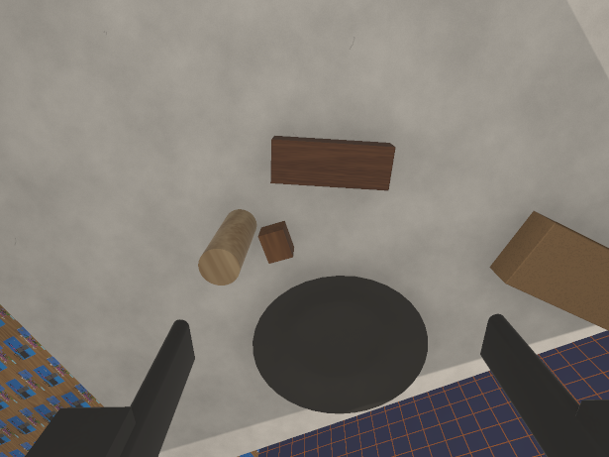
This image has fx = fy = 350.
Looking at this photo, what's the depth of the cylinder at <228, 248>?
259 millimeters
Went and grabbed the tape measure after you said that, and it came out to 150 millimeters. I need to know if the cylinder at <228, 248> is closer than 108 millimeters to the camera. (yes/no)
no
